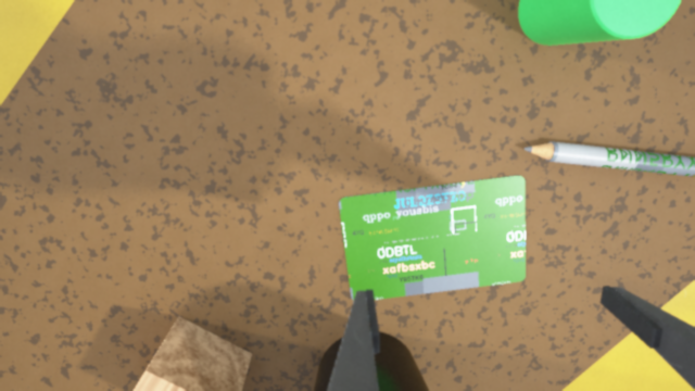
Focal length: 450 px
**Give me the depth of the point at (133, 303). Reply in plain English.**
219mm.

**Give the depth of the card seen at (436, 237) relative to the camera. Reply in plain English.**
The card seen at (436, 237) sits about 213mm away.

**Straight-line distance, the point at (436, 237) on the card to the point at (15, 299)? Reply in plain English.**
Roughly 203mm in a straight line.

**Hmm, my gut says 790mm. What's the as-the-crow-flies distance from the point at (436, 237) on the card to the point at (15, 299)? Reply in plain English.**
The distance is about 203mm.

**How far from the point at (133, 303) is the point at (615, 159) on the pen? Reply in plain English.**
Approximately 232mm.

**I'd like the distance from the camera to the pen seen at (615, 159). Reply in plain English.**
Approximately 197mm.

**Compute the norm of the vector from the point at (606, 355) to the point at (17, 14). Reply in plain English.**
Straight line: 315mm.

